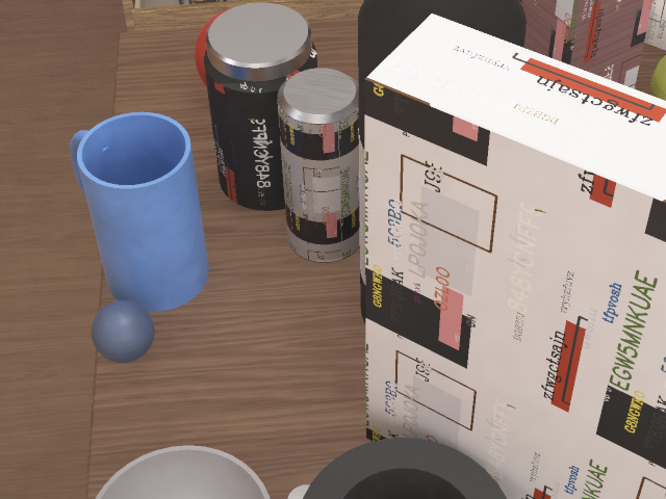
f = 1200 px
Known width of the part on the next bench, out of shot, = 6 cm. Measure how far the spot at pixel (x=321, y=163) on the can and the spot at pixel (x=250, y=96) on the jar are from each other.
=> About 7 cm.
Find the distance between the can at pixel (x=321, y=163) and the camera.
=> About 75 cm.
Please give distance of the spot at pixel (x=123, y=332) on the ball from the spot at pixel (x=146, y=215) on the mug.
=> About 7 cm.
